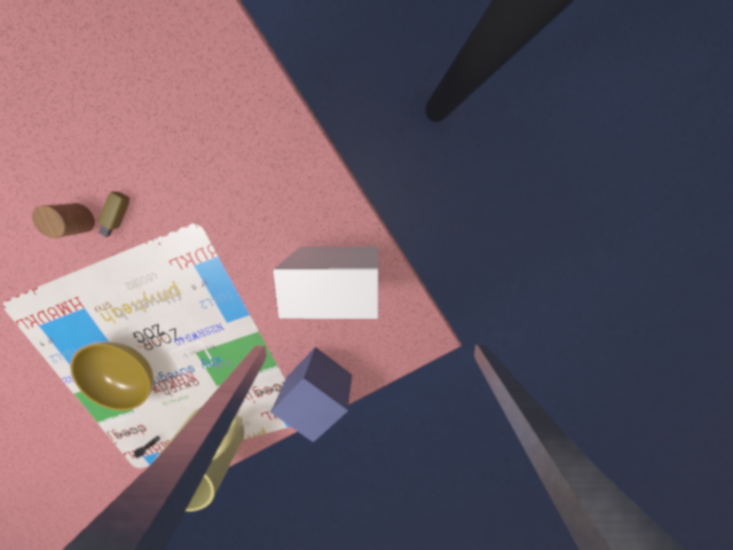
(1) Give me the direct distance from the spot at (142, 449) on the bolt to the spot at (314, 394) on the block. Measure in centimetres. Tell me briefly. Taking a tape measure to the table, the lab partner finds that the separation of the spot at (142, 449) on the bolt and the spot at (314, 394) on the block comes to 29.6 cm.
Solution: You said it's 29.6 centimeters.
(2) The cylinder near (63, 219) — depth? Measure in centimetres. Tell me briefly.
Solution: That's 27.6 centimeters.
